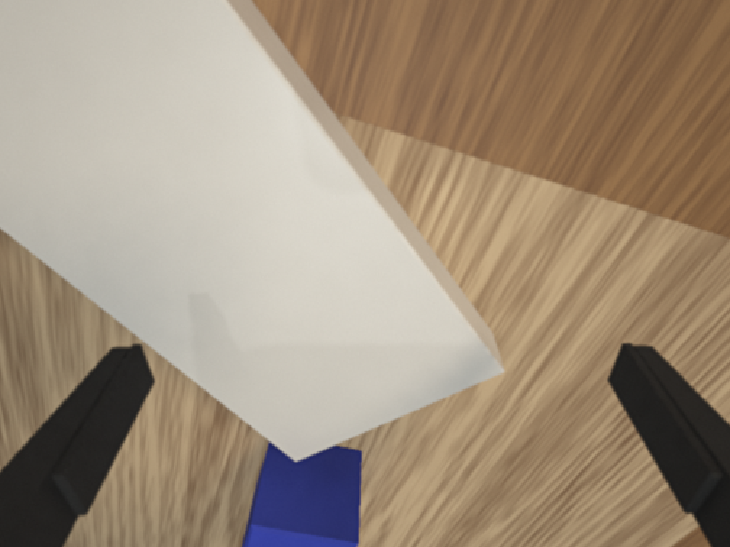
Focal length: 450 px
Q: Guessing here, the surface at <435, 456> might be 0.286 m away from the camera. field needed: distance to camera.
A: 0.209 m
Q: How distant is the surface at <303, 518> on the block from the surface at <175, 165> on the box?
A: 0.137 m
